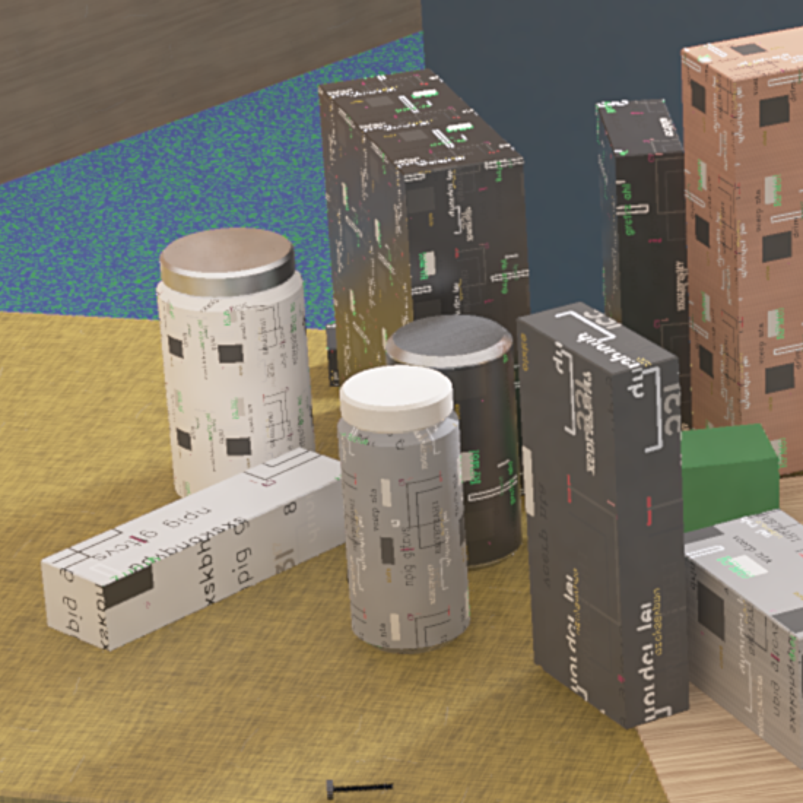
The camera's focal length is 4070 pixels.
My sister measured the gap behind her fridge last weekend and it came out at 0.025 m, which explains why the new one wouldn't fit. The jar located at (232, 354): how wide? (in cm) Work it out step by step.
Distance ≈ 218.8 cm
Opposite edges: (163, 366), (307, 353)
Span in the image = √((307 − 163)² + (366 − 353)²) = 145 px
Actual span = distance × span in the image ÷ focal length = 218.8 × 145 ÷ 4070 = 7.8 cm
